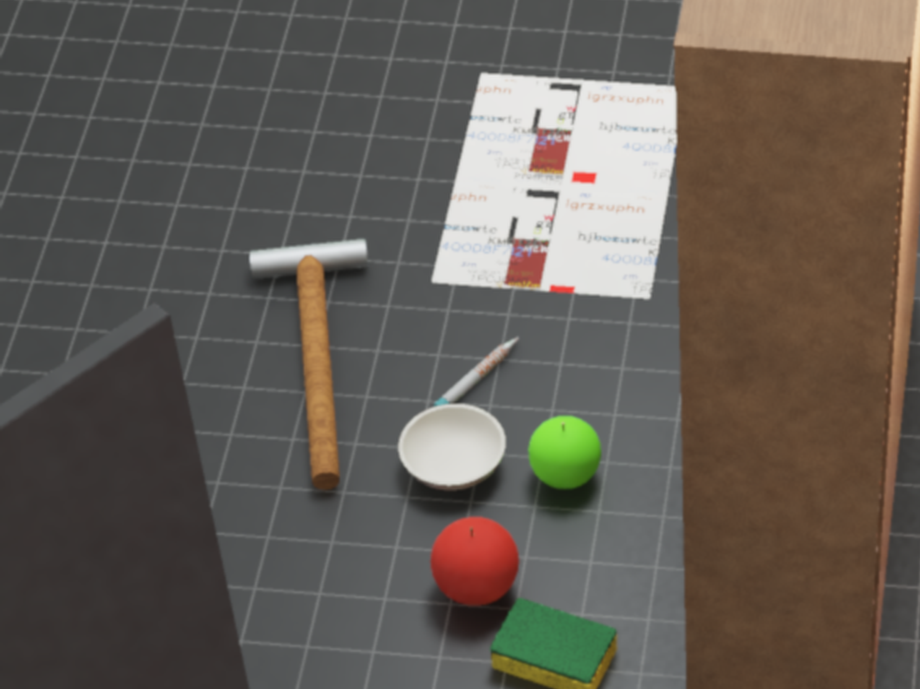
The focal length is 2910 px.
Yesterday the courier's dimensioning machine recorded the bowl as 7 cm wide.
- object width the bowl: 7 cm
